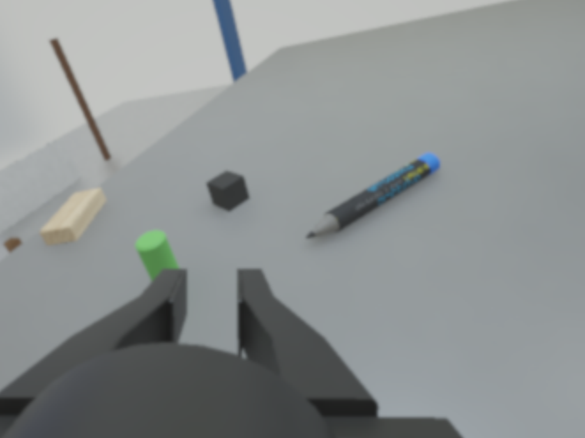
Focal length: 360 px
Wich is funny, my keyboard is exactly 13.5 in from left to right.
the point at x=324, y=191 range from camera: 12.3 in.
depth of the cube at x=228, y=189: 11.8 in.
